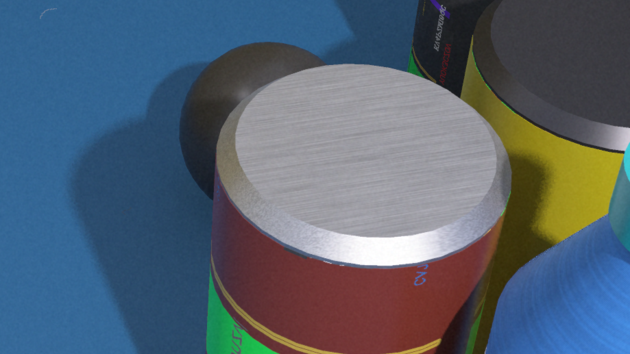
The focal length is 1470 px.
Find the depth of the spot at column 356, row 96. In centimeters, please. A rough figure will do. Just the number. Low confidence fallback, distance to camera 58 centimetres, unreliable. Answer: 34
